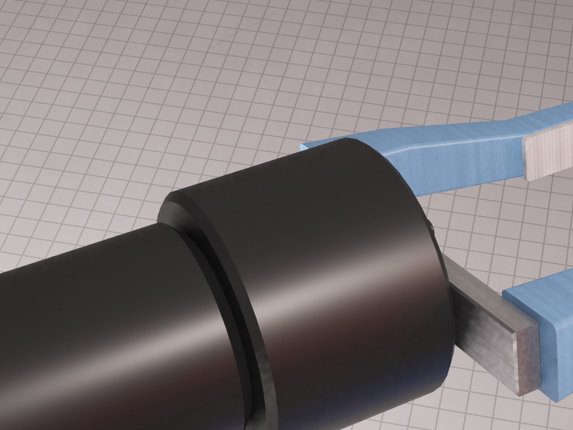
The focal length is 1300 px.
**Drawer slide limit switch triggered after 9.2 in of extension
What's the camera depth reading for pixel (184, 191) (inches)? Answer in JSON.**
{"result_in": 10.3}

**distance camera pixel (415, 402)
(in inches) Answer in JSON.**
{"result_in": 28.1}

